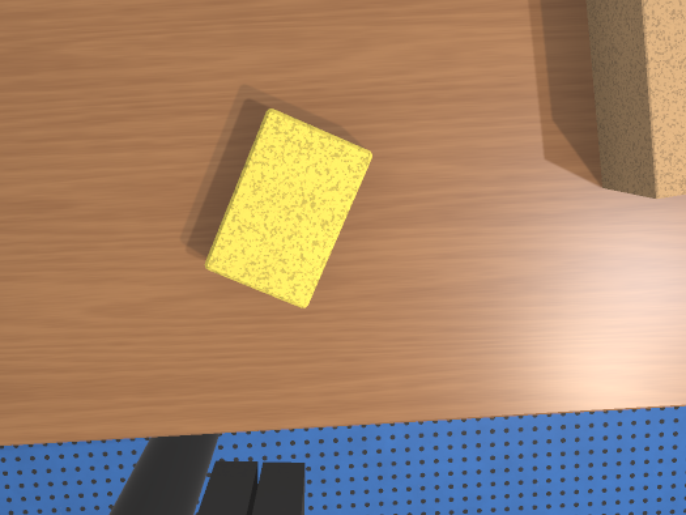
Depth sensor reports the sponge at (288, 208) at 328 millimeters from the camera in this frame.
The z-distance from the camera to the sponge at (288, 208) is 328 millimeters.
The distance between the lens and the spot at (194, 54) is 333 millimeters.
